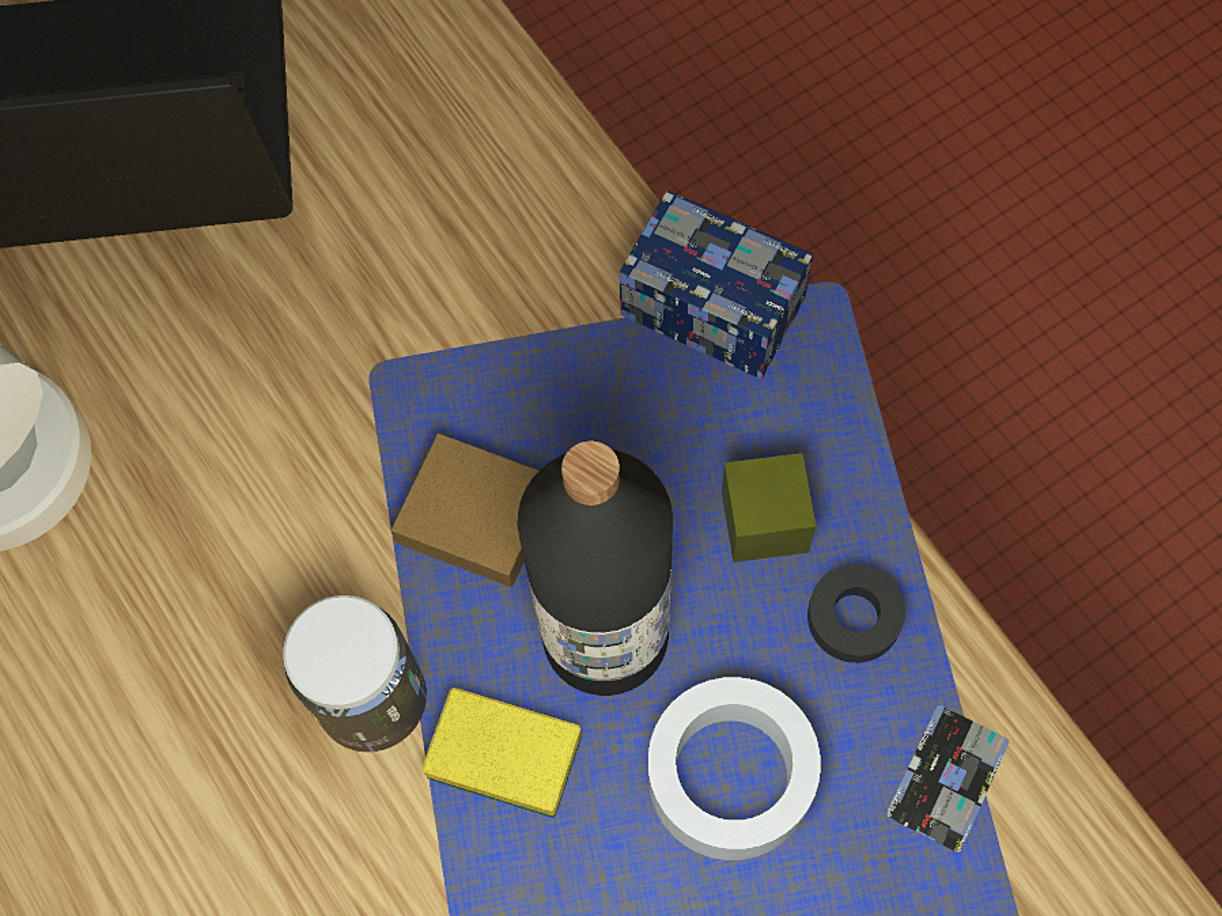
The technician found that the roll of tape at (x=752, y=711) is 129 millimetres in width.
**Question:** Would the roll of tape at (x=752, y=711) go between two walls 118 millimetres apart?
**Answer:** No.

